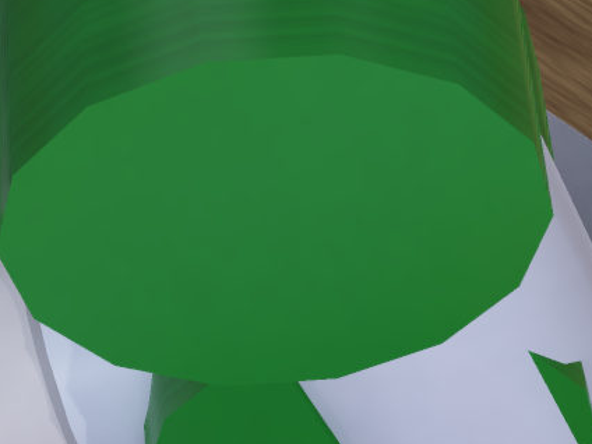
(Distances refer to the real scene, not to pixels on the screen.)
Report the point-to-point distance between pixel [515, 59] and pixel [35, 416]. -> ~177 millimeters
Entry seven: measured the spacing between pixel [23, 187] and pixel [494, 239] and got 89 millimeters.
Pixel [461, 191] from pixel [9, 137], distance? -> ~82 millimeters
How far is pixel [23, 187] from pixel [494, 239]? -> 89 millimeters
